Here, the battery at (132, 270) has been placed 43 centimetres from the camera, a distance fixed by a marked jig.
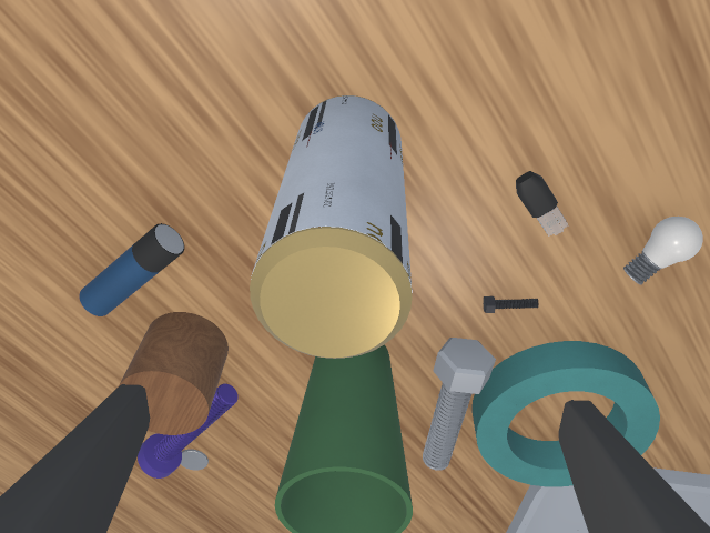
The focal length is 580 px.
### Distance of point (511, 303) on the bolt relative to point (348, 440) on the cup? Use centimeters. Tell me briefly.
17.2 cm

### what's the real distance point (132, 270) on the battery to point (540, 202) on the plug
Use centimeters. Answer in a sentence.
I get 29.9 cm.

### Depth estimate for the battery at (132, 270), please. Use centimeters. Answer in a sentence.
The depth is 43 cm.

